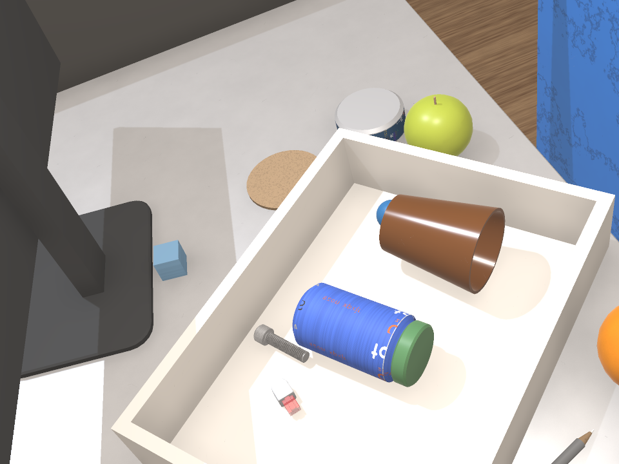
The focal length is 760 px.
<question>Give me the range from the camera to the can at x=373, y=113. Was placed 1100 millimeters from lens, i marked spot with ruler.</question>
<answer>1100 millimeters</answer>
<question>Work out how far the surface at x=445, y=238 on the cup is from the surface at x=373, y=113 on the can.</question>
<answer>310 millimeters</answer>
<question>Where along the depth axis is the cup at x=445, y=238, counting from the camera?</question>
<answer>855 millimeters</answer>
